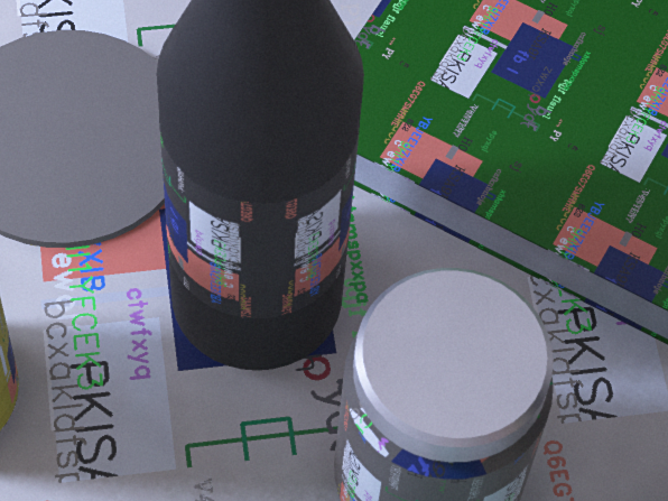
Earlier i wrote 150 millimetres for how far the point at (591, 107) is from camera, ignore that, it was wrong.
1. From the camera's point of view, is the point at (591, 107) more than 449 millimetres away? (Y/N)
Y
